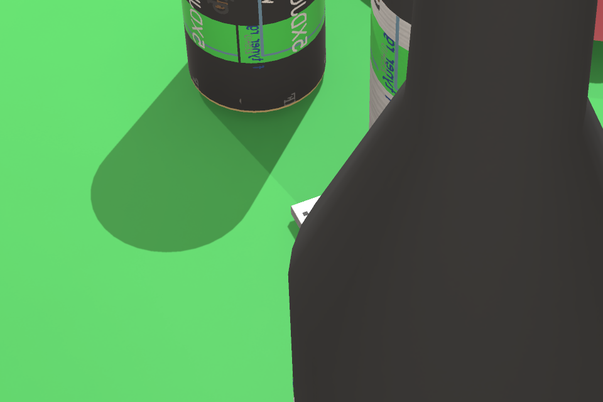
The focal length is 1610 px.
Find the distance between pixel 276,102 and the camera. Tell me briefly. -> The depth of pixel 276,102 is 60.2cm.
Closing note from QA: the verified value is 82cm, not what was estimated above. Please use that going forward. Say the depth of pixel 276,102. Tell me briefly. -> The depth at pixel 276,102 is 82cm.
